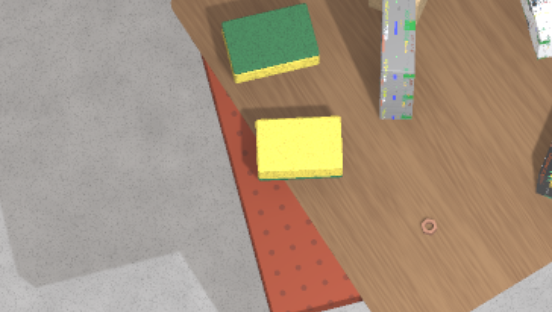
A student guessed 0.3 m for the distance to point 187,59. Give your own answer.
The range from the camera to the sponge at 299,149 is 4.17 m.
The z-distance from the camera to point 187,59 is 5.04 m.
